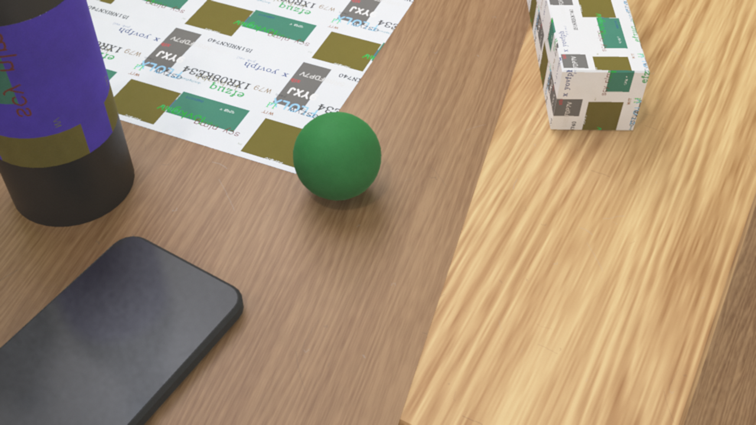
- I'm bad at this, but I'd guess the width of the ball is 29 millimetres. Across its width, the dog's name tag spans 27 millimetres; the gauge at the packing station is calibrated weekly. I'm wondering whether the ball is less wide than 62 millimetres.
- yes
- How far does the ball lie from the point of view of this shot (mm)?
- About 400 millimetres.
